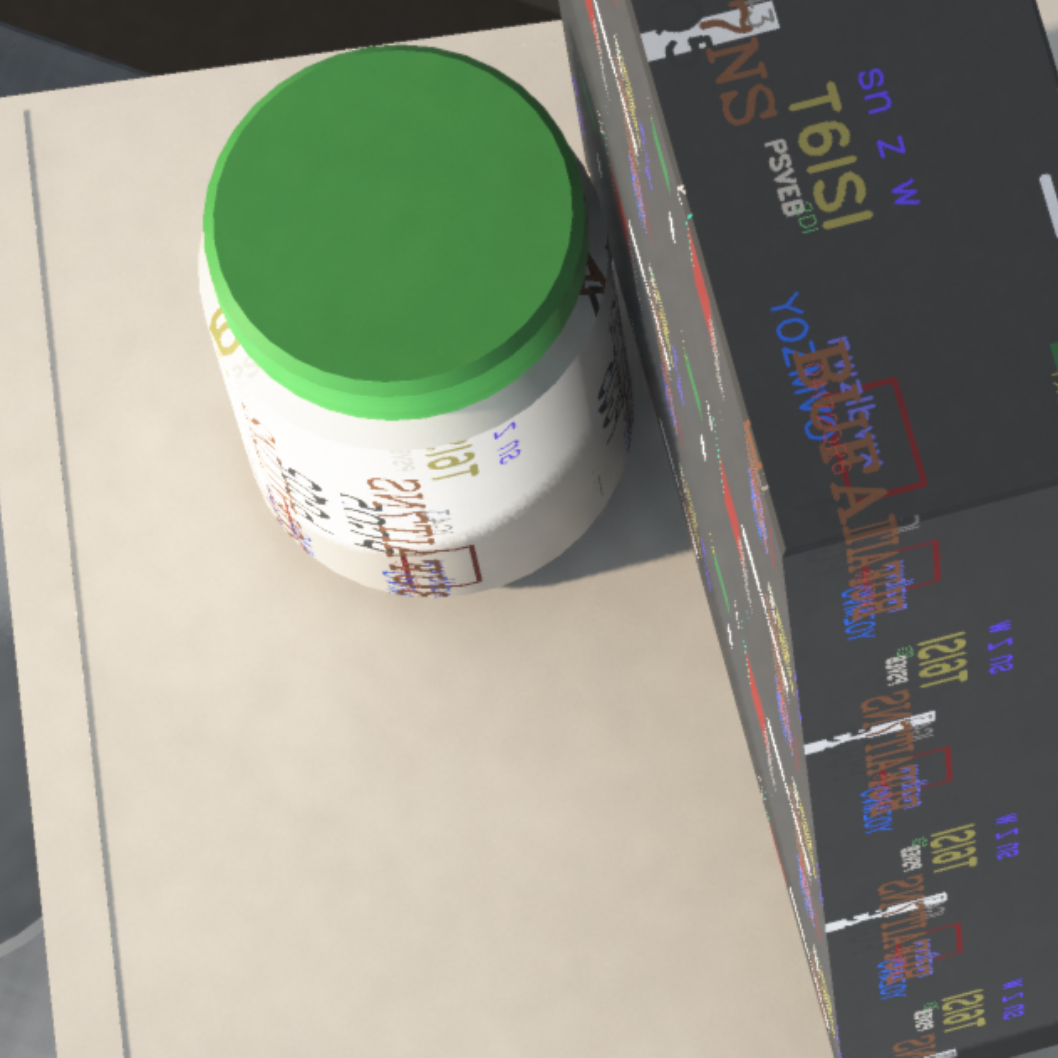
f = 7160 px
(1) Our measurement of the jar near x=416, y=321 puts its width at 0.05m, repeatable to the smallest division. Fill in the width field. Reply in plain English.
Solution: I'll go with the given 0.05m.
